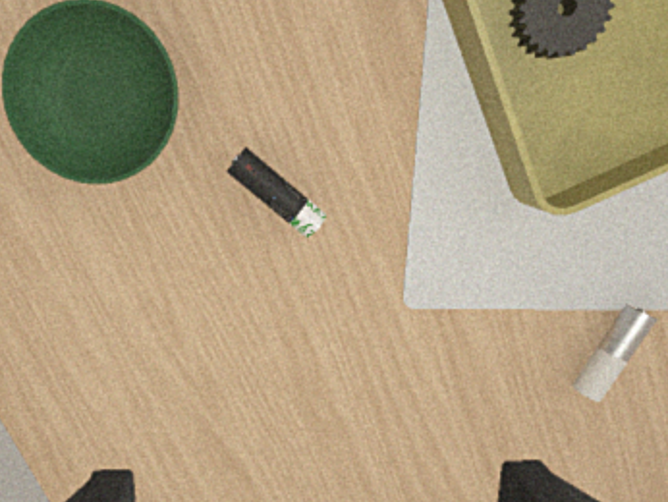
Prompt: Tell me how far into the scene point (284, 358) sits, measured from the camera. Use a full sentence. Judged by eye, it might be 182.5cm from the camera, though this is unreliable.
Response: Along the camera's viewing axis, point (284, 358) is 42.4cm out.

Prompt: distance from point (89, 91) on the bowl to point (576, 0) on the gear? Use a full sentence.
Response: The direct distance between point (89, 91) on the bowl and point (576, 0) on the gear works out to 30cm.

